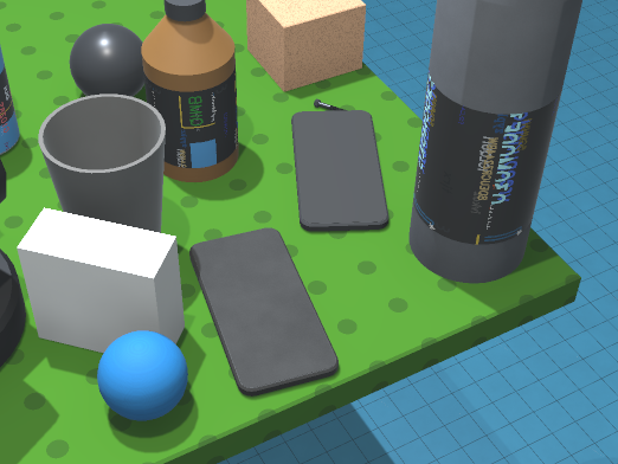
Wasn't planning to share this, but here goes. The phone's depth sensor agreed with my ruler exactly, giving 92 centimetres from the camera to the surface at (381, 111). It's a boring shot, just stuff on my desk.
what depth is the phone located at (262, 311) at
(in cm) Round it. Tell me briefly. Depth: 74 centimetres.
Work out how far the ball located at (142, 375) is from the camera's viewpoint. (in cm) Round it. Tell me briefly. 65 centimetres.
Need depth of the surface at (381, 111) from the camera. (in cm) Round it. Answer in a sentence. You said it's 92 centimetres.
